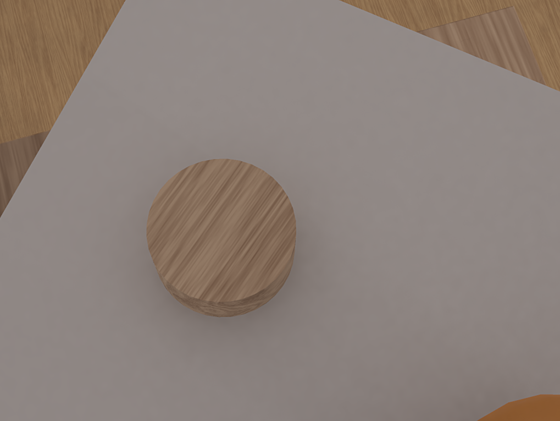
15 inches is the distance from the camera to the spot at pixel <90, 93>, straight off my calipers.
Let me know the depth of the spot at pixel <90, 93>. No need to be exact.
15 inches
